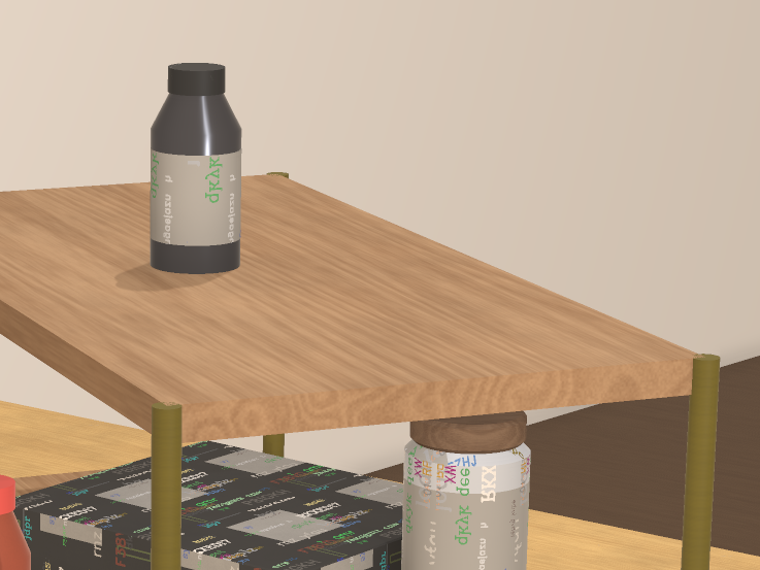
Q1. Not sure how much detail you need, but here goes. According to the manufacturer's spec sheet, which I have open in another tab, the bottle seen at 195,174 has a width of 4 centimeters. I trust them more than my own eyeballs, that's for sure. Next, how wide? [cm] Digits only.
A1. 4

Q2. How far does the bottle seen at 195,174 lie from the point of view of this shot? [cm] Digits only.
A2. 145

